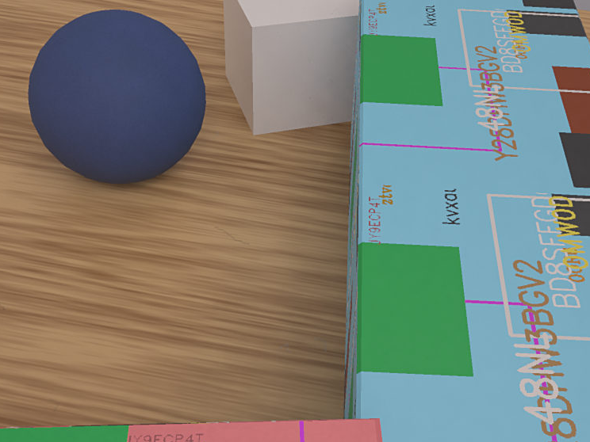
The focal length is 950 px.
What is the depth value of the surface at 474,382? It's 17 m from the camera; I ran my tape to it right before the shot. Roughly 17.2 centimetres. The 17 m figure must have the wrong number or unit.
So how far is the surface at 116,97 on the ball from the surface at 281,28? 6.9 centimetres
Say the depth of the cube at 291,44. 33.3 centimetres
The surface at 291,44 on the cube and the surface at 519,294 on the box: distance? 16.9 centimetres
